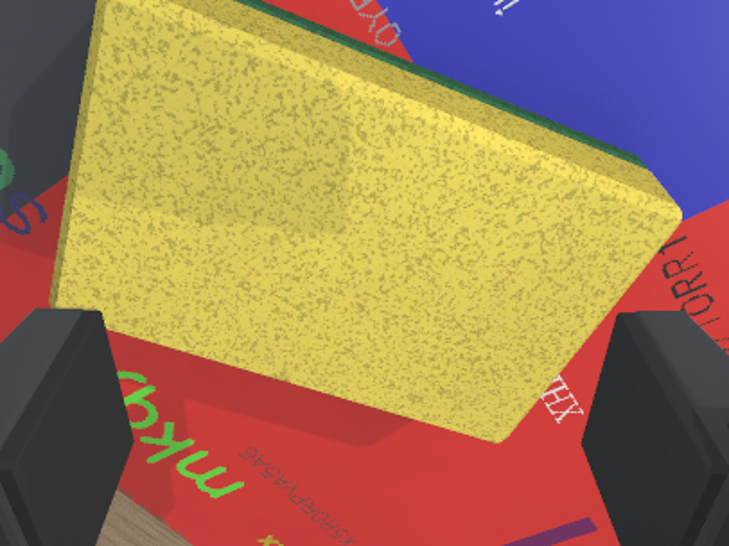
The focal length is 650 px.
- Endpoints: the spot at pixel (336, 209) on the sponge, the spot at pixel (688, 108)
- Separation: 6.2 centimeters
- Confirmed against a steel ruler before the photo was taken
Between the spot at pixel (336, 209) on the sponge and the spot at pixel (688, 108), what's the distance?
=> You said it's 6.2 centimeters.
